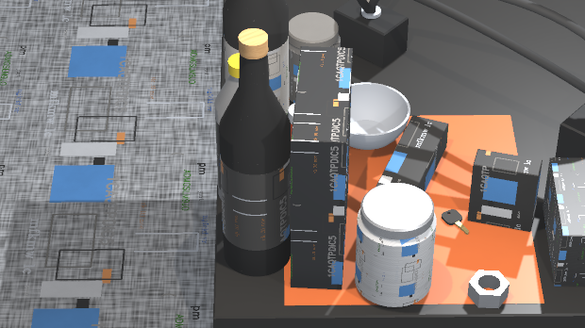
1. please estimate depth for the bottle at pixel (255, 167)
About 1.69 m.
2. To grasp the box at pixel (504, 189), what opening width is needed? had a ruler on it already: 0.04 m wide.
0.04 m.
